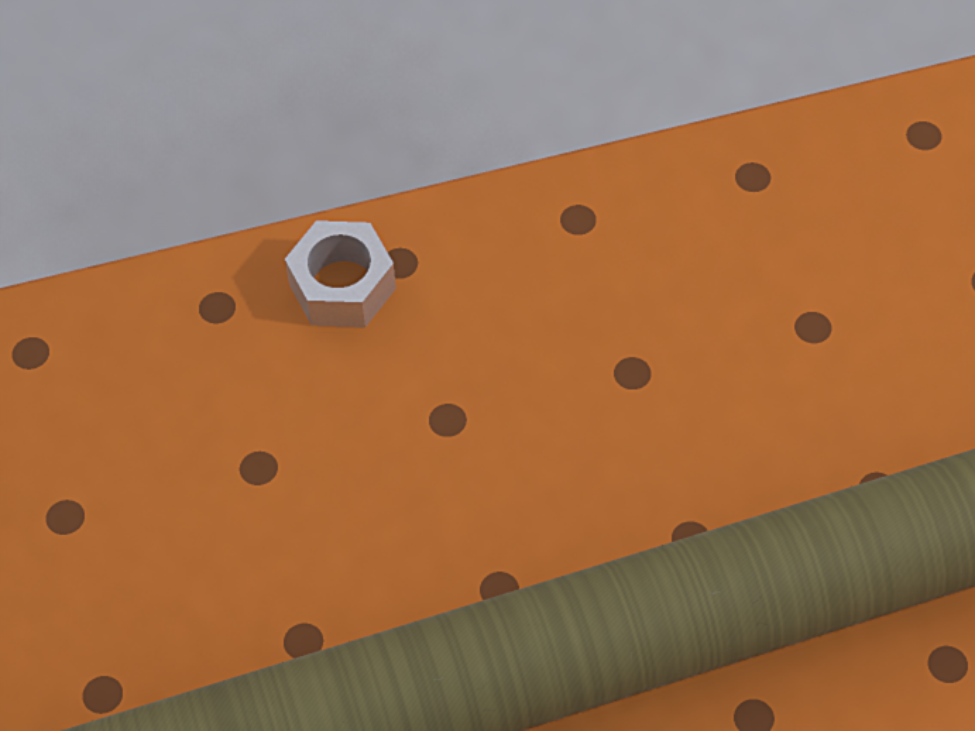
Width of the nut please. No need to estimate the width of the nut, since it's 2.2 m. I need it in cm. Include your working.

2.2 m can't be right, so I'll go by the picture.
Distance ≈ 51.3 cm
Endpoints: (286, 272), (393, 276)
Apparent size = sqrt((393 - 286)^2 + (276 - 272)^2) = 107 px
Focal length ≈ 2510 px
Physical size = distance * apparent size / focal length = 51.3 * 107 / 2510 = 2.2 cm
